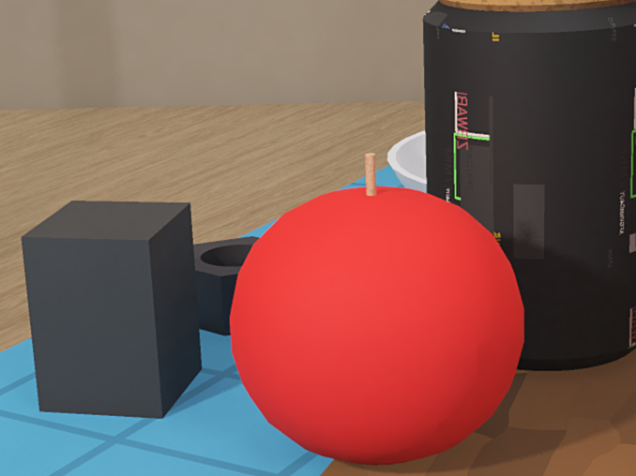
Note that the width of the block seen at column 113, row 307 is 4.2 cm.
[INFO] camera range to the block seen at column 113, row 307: 34.2 cm
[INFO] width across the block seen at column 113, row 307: 4.2 cm
